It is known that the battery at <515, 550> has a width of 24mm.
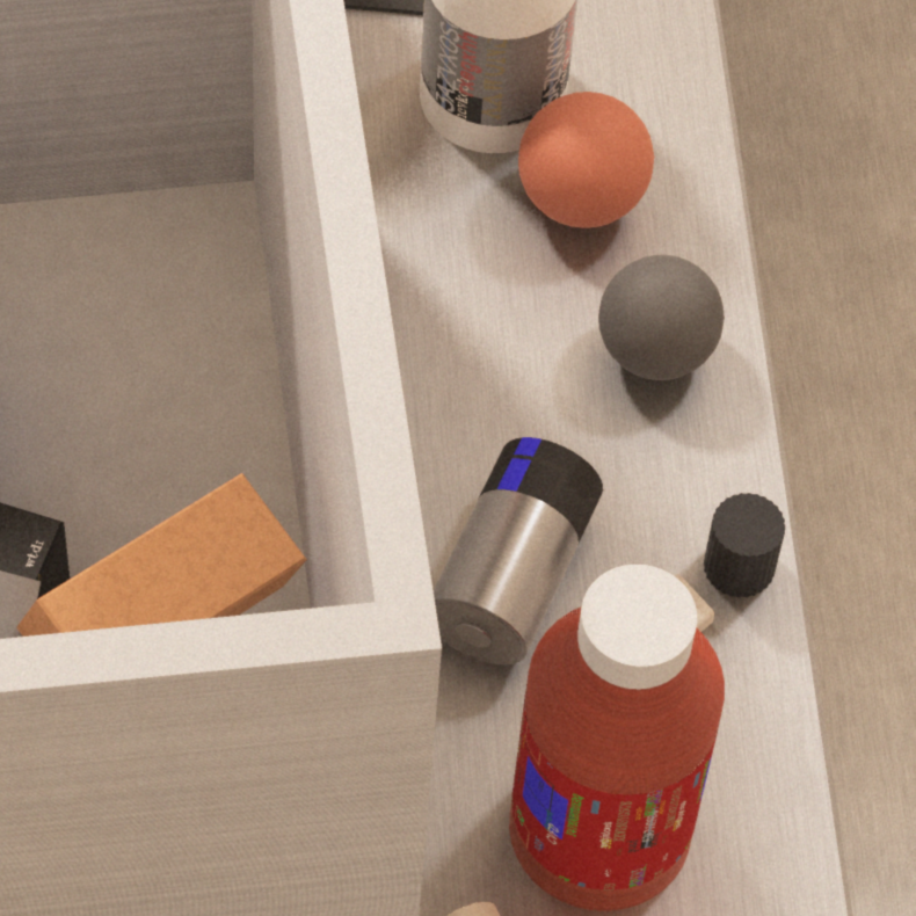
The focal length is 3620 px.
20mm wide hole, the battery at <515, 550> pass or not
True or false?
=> False
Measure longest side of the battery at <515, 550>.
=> It's 50mm long.
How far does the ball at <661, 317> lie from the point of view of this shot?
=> The camera is 811mm from the ball at <661, 317>.
